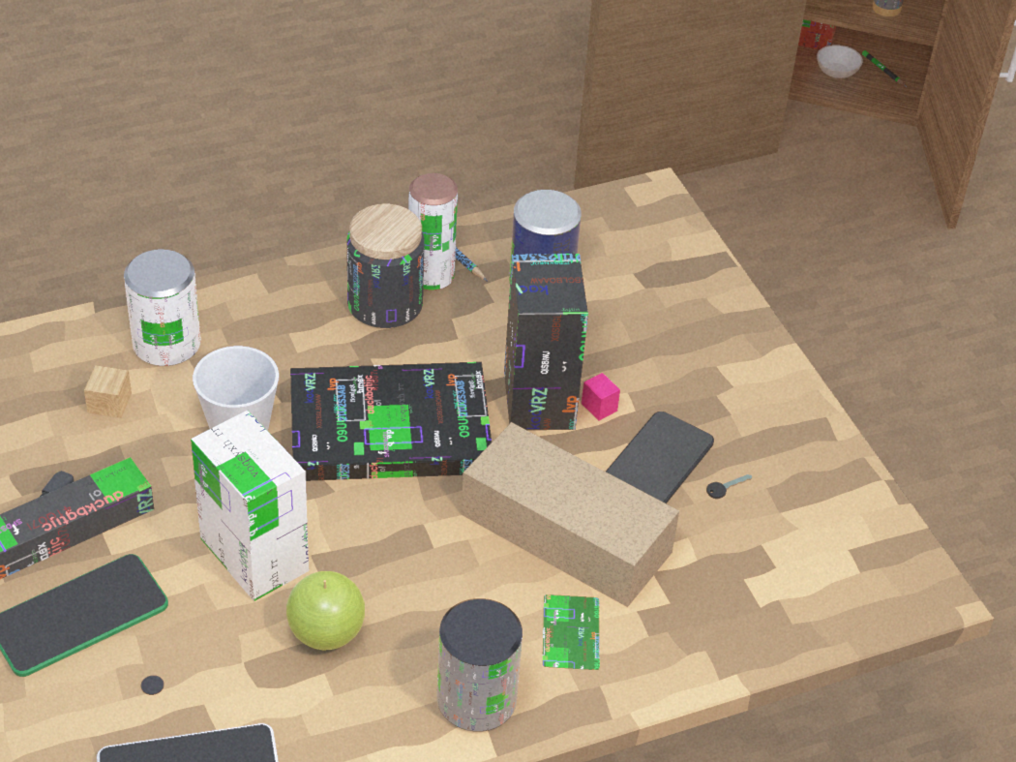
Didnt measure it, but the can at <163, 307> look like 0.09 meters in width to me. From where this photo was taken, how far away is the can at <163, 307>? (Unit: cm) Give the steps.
True size ~ 7.1 cm
Endpoints: (129, 310), (196, 304)
Size in the image = sqrt((196 - 129)**2 + (310 - 304)**2) = 67 px
Focal length ~ 1920 px
Distance = focal length * true size / size in the image = 1920 * 7.1 / 67 = 203.5 cm
